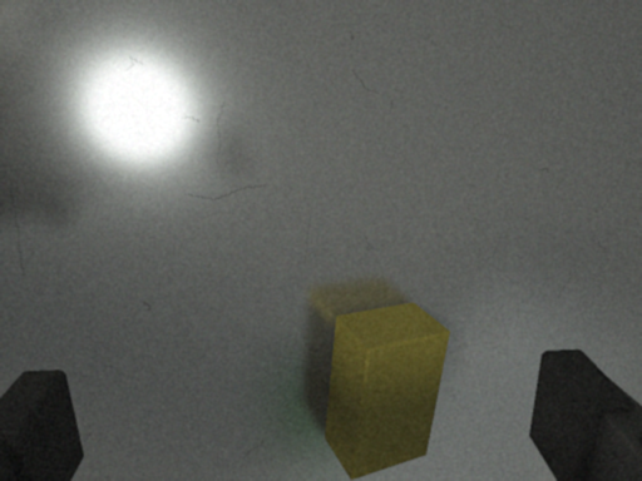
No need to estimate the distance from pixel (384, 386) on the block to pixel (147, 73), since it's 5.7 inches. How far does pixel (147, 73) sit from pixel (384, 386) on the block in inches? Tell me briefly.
Straight line: 5.7 inches.

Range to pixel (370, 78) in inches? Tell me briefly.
7.2 inches from the camera.

